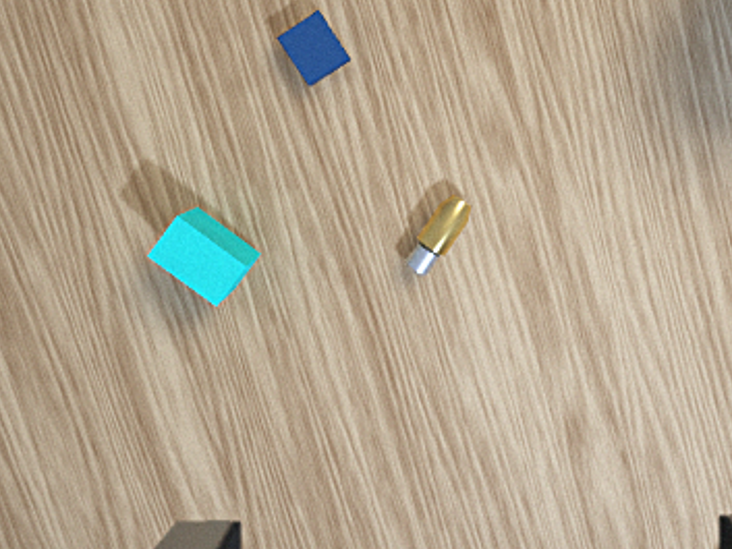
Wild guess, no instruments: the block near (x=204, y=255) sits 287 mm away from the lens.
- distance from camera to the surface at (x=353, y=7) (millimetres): 408
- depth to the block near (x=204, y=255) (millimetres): 397
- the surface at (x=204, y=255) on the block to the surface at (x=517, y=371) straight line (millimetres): 156
